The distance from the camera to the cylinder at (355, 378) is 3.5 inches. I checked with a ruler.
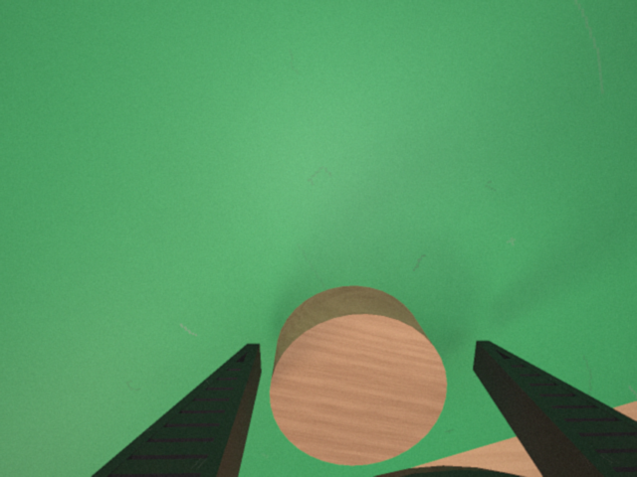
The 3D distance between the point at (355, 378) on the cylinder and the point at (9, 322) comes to 4.2 inches.
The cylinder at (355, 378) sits 3.5 inches from the camera.
